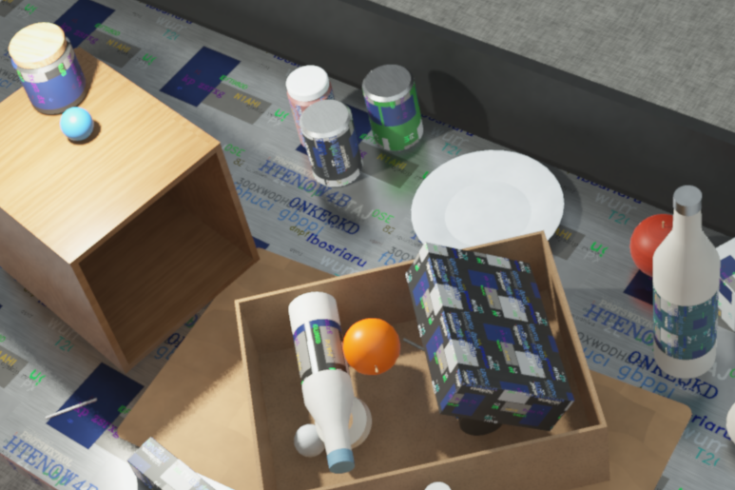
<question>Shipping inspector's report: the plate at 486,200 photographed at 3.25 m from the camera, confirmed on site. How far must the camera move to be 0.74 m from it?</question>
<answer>2.51 m.</answer>
